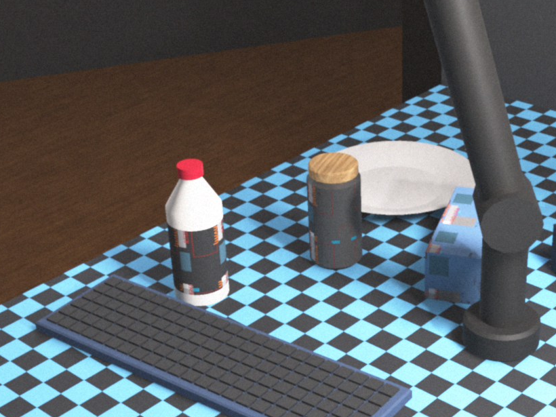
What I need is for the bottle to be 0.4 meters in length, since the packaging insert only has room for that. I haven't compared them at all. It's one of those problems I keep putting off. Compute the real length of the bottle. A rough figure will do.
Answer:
Approx. 0.2 meters.
